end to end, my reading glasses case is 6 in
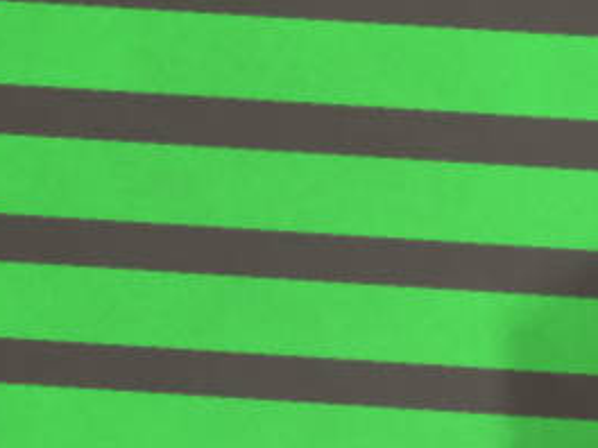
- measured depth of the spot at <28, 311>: 5 in
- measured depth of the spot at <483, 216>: 5 in
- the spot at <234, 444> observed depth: 5 in
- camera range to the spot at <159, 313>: 5 in
